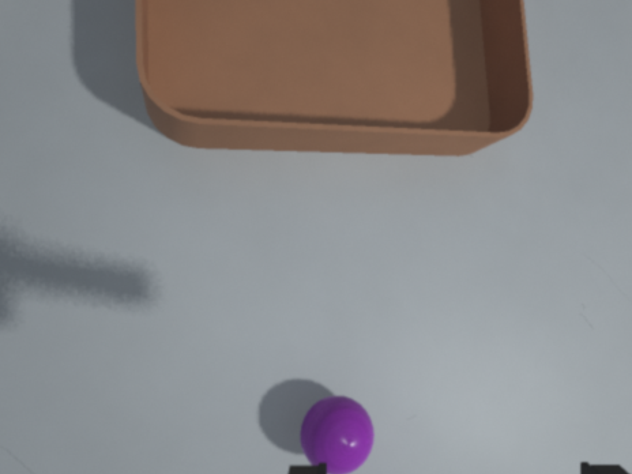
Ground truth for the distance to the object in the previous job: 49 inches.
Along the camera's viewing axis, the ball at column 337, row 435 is 9.6 inches out.
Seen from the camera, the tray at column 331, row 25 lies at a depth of 12 inches.
